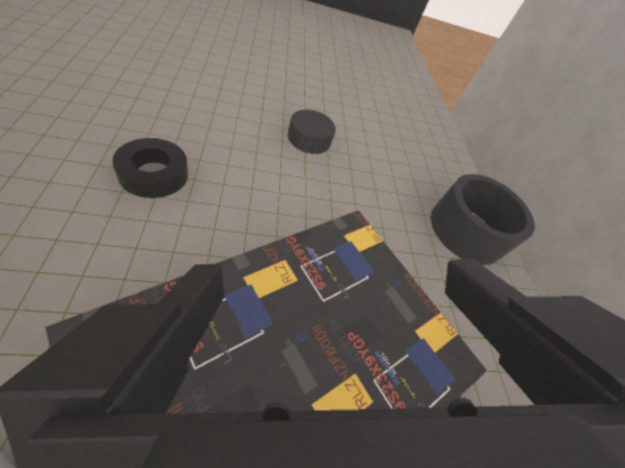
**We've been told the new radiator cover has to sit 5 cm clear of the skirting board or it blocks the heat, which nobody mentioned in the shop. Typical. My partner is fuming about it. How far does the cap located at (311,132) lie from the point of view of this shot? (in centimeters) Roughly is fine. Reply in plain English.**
37 cm from the camera.

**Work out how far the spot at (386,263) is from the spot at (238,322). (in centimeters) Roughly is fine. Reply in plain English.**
Approximately 13 cm.

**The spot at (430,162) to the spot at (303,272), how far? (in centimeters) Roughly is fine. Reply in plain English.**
That's roughly 29 cm.

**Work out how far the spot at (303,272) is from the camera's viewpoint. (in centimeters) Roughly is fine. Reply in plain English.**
Looks like 25 cm.

